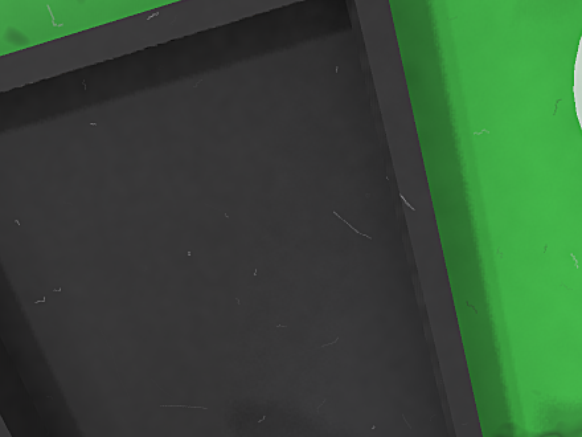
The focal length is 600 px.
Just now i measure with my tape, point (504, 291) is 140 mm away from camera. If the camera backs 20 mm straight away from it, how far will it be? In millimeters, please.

160 mm

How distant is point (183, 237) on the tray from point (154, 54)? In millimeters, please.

~38 mm

